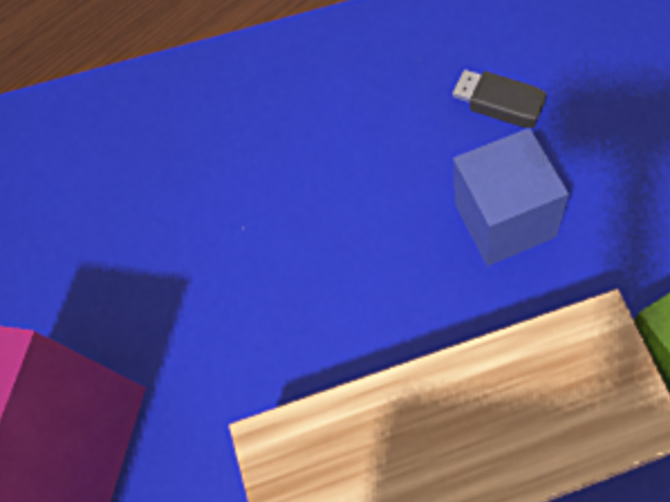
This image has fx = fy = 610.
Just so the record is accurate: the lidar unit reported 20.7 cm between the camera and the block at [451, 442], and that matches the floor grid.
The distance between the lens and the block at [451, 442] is 20.7 cm.
